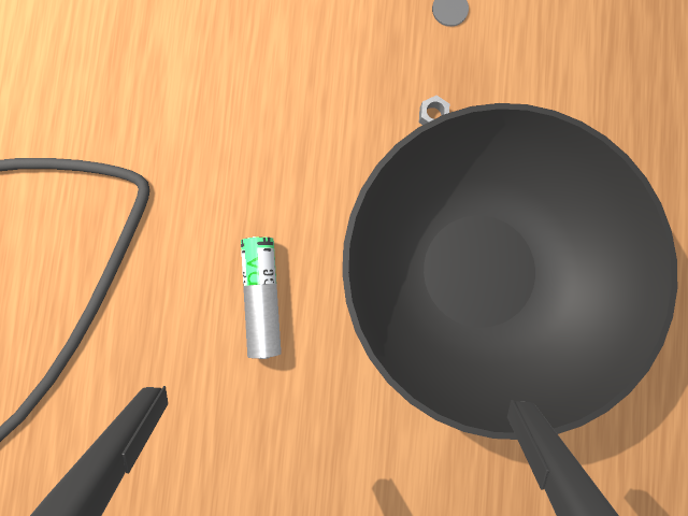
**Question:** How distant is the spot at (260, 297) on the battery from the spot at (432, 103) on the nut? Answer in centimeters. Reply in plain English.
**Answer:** It's about 15 centimeters.

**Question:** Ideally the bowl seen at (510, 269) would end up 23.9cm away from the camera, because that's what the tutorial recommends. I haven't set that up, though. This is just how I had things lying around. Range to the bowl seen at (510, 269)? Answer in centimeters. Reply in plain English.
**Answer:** The camera is 24.9 centimeters from the bowl seen at (510, 269).

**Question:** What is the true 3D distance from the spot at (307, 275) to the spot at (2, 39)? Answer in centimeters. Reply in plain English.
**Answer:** Approximately 23.3 centimeters.

